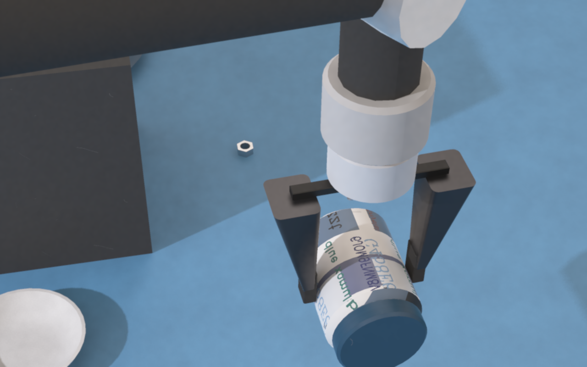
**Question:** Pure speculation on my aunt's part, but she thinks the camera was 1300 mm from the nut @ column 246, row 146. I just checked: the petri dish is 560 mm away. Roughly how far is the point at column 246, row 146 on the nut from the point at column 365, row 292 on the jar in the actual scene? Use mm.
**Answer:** 430 mm

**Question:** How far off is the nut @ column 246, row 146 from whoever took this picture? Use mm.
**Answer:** 1057 mm

